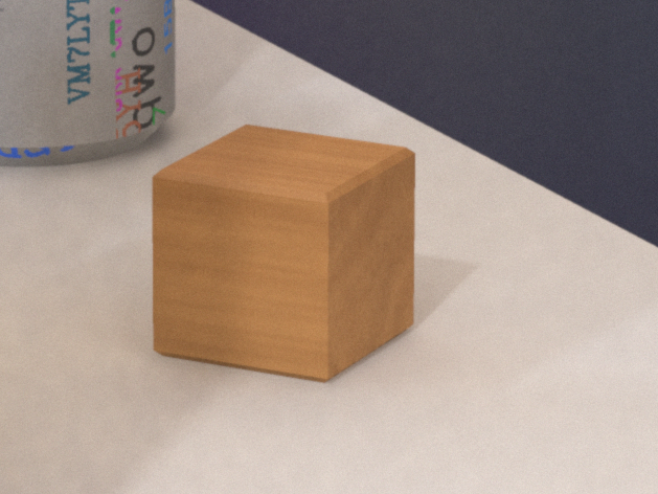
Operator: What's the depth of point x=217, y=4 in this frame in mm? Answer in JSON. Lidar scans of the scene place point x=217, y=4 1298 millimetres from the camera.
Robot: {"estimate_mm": 1298}
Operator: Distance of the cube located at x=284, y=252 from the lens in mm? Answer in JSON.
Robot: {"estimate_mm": 822}
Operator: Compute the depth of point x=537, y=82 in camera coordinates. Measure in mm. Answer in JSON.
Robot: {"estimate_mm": 1150}
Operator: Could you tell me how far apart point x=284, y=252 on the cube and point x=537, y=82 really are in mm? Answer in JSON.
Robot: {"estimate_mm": 335}
